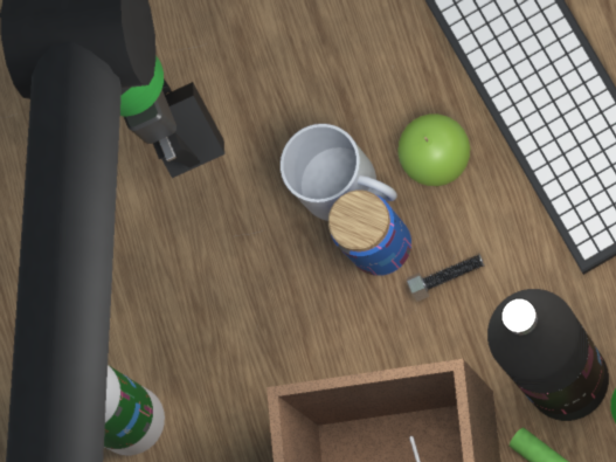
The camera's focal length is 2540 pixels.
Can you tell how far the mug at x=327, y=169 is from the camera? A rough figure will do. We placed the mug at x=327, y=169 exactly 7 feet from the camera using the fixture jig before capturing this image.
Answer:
7 feet
